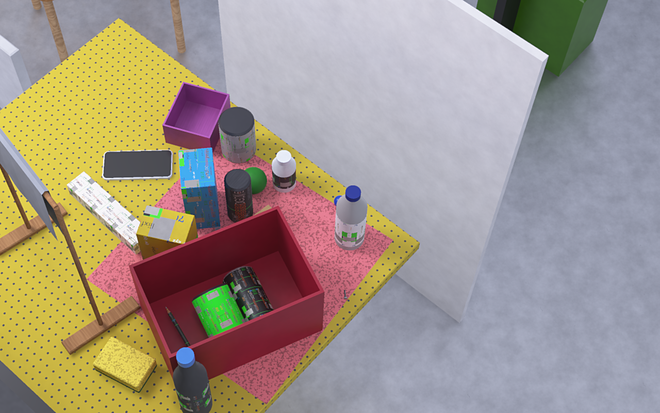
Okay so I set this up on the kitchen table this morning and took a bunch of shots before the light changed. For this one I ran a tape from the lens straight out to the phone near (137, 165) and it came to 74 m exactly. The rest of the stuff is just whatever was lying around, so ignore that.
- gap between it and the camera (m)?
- That 74 m doesn't fit this picture. I'd estimate 2.23 m.
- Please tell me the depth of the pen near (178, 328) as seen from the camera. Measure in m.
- Close to 2.03 m.
